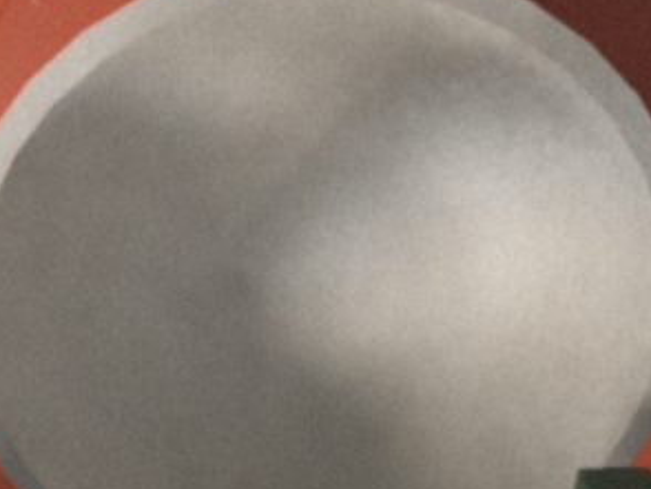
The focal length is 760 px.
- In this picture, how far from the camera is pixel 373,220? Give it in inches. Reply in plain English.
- It's roughly 4.1 inches from the lens.
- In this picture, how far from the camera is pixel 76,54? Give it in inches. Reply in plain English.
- It's about 2.8 inches away.
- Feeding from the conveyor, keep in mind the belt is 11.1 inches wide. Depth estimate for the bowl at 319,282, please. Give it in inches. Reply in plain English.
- 4.2 inches or so.
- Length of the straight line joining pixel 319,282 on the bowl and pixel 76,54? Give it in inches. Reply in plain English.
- 1.9 inches or so.
